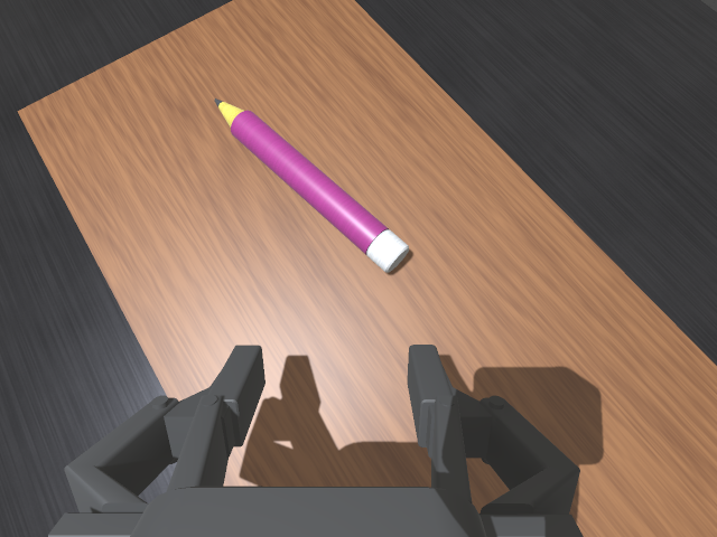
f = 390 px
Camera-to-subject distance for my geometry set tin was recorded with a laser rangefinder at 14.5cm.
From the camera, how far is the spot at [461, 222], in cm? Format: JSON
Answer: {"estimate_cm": 21.7}
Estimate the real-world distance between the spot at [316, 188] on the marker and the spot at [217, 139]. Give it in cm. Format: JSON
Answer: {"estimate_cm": 8.1}
